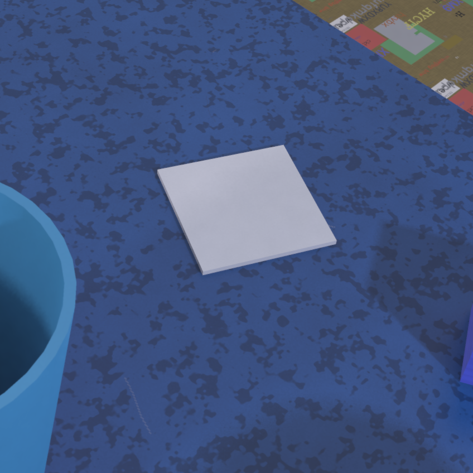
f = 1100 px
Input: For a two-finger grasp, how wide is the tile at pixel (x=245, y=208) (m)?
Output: The tile at pixel (x=245, y=208): about 0.056 meters.
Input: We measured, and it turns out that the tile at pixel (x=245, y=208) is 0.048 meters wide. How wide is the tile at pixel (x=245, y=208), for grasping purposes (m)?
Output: 0.048 meters
